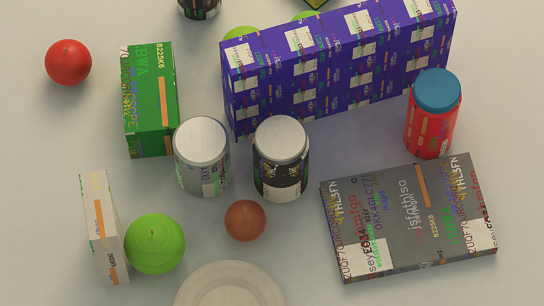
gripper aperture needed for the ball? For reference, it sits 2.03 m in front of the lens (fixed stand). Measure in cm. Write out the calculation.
Depth = 203.0 cm (as stated)
Edges: (230, 205), (260, 235)
Span in pixels = √((260 − 230)² + (235 − 205)²) = 42 px
Focal length ≈ 1470 px
Physical span = depth × span in pixels ÷ focal length = 203.0 × 42 ÷ 1470 = 5.8 cm
